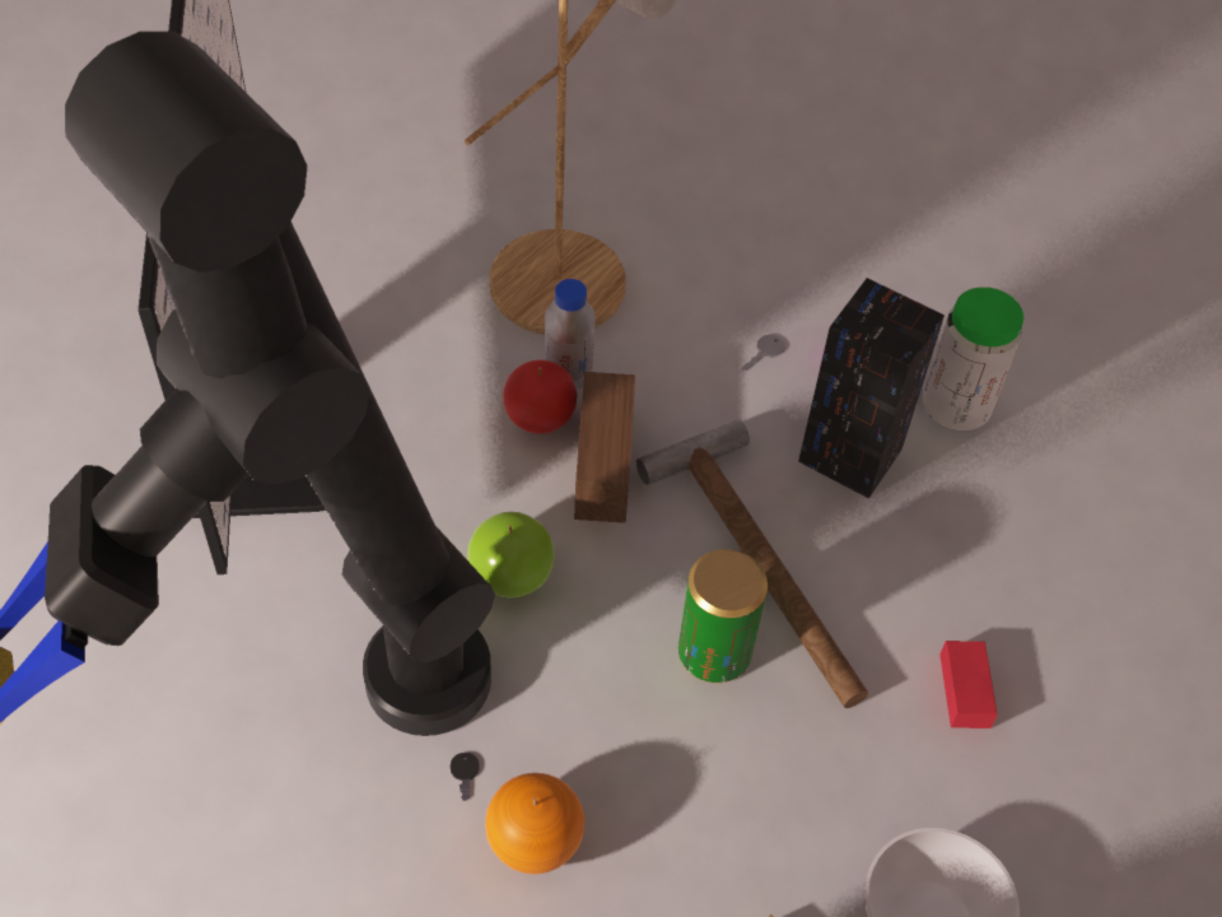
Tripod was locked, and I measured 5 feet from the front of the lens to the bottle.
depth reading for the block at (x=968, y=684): 5 feet
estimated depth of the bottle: 5 feet
